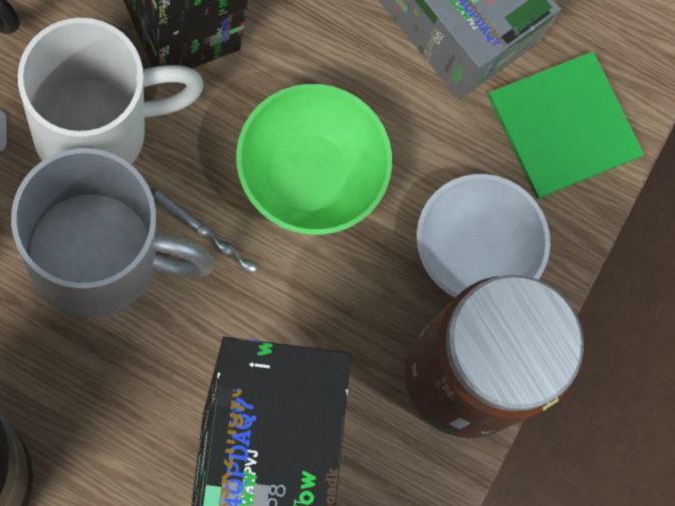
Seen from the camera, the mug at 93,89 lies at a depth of 968 millimetres.
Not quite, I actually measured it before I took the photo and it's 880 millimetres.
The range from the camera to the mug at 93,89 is 880 millimetres.
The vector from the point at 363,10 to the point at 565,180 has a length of 155 millimetres.
